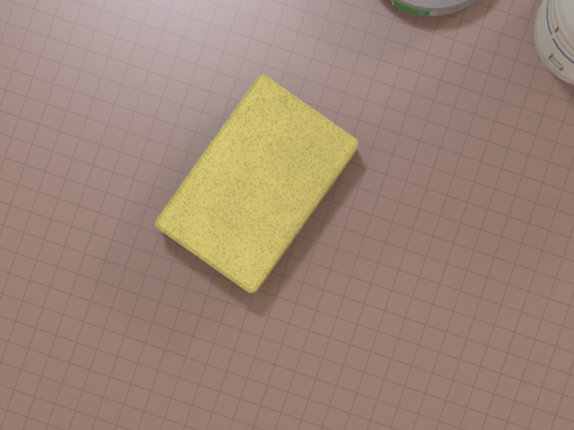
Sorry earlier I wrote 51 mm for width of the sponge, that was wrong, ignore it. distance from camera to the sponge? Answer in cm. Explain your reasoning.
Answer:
Actual size ≈ 6.9 cm
Opposite edges: (207, 148), (308, 219)
Size in the image = sqrt((308 - 207)^2 + (219 - 148)^2) = 123 px
Focal length ≈ 1770 px
Depth = focal length * actual size / size in the image = 1770 * 6.9 / 123 = 99.3 cm
